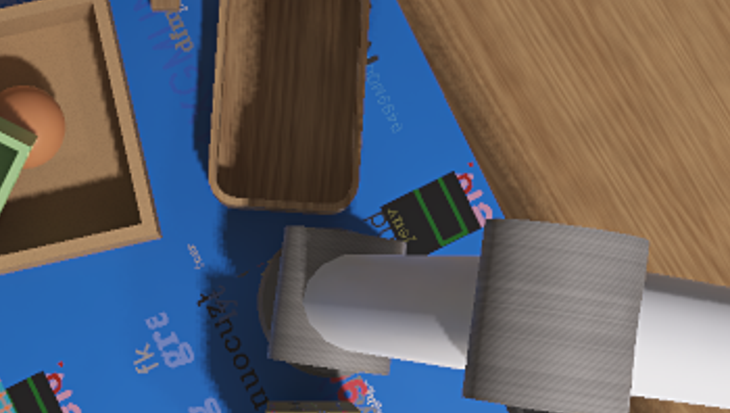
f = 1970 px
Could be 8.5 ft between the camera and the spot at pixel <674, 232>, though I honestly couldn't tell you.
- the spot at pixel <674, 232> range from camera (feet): 8.3
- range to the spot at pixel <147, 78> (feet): 5.3
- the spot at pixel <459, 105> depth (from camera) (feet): 8.3
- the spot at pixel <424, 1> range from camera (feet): 8.3
